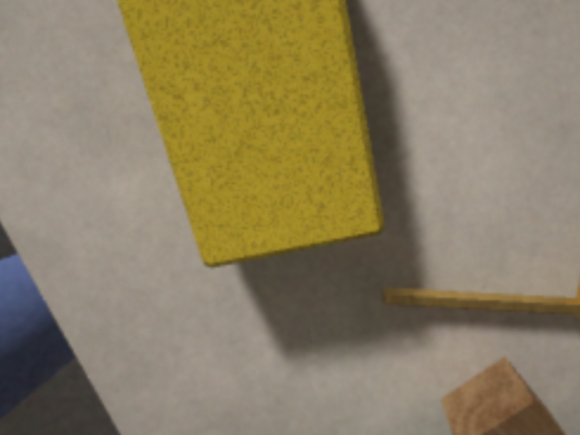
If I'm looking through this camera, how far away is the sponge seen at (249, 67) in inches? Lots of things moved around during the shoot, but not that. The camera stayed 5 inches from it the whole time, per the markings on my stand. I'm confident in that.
5
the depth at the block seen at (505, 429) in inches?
5
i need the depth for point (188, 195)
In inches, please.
5
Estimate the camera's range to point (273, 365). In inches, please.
7
